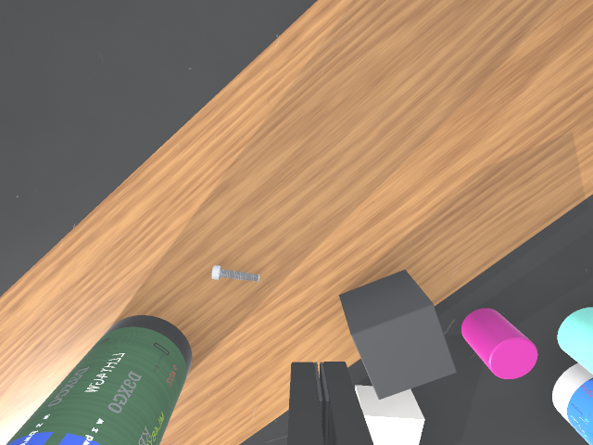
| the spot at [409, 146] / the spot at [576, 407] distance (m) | 0.227 |
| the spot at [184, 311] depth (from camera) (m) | 0.244 |
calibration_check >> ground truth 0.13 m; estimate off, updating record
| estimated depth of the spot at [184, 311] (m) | 0.13 |
